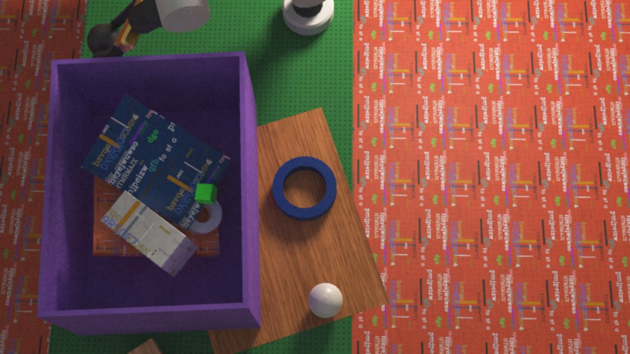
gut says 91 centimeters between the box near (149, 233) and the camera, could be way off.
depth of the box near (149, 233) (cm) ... 124
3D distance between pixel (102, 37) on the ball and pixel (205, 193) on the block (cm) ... 35
